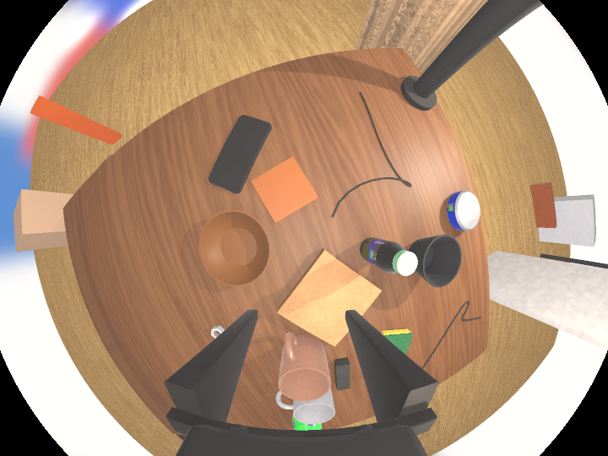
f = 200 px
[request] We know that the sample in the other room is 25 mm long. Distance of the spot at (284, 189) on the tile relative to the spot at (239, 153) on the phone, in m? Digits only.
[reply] 0.107
